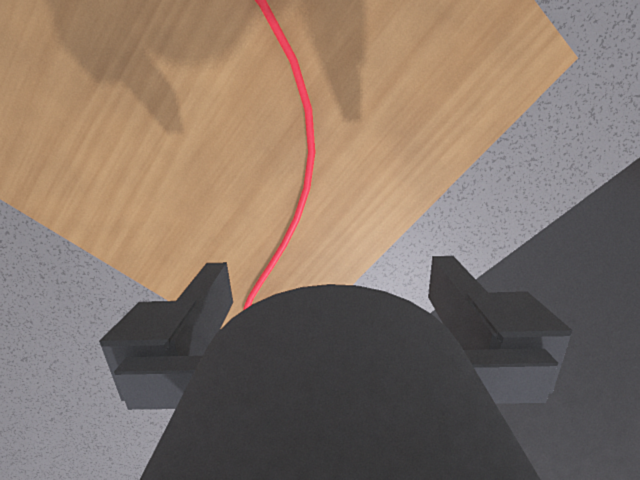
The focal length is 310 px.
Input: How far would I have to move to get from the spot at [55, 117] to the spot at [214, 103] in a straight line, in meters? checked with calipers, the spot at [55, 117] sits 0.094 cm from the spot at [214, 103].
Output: 0.094 cm can't be right. It looks like about 0.094 metres.
